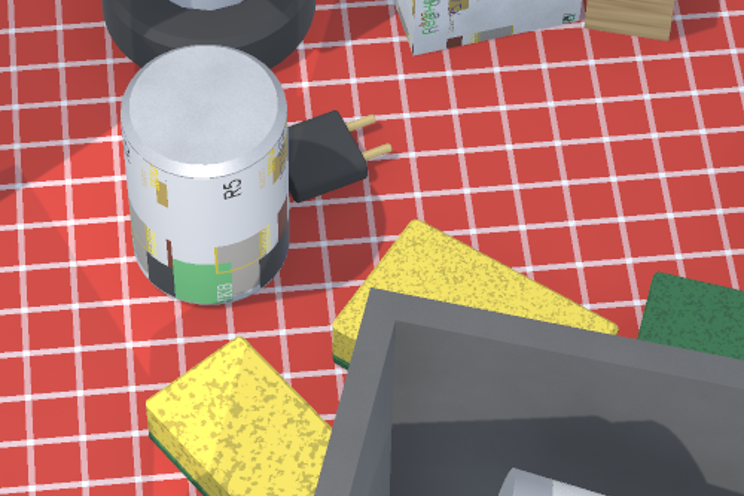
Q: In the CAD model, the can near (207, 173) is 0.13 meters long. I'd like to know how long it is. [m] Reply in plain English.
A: That's given as 0.13 meters.
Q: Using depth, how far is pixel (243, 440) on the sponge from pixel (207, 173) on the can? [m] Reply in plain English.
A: Straight line: 0.12 meters.
